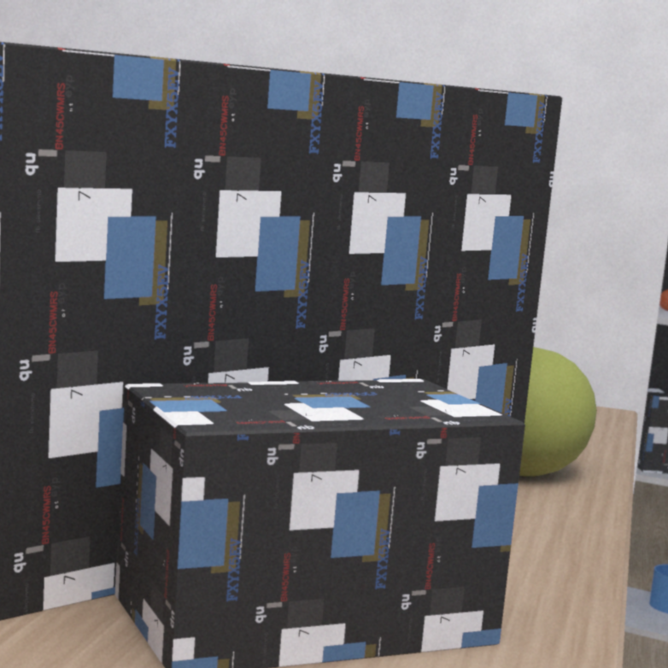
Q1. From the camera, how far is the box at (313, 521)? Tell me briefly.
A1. 372mm.

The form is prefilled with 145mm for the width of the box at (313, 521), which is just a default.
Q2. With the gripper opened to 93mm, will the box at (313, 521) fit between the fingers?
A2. no

